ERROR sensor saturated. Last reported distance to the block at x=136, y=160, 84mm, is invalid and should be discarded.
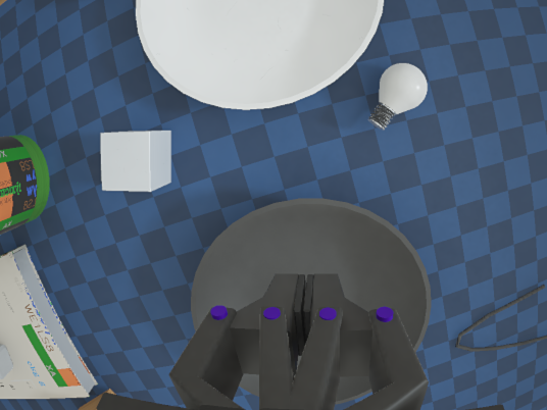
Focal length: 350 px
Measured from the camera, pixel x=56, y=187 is 227mm away.
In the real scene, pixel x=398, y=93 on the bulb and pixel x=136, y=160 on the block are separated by 146mm, point to point.
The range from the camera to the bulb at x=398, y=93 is 171mm.
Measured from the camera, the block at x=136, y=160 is 184mm away.
